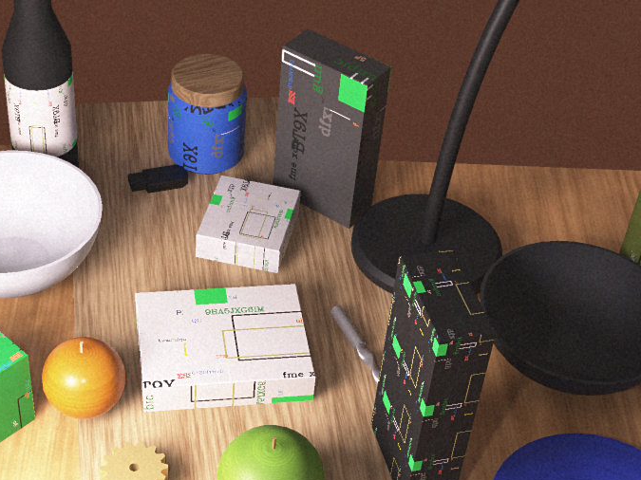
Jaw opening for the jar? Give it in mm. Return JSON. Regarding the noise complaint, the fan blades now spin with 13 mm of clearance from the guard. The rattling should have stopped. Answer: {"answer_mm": 71}
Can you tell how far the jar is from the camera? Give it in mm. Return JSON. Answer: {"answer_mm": 1175}
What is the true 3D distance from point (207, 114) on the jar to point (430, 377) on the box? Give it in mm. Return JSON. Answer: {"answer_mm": 413}
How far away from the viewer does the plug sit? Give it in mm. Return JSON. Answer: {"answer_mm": 1206}
